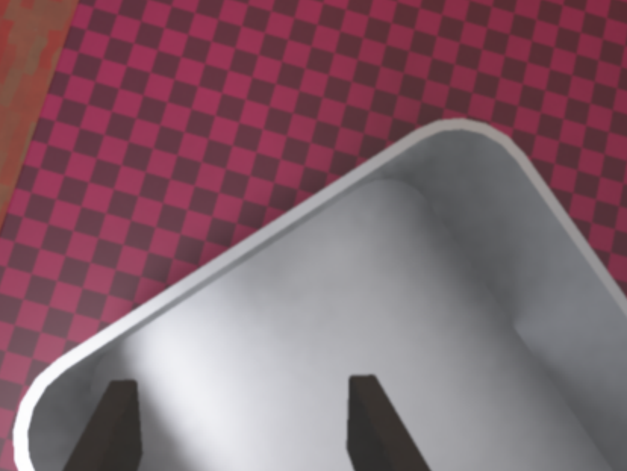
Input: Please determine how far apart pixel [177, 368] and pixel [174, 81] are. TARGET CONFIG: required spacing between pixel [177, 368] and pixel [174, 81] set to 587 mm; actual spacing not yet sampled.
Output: 145 mm.
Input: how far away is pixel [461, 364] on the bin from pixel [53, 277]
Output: 204 mm.
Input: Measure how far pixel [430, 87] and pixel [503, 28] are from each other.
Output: 54 mm.
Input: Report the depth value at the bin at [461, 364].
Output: 238 mm.
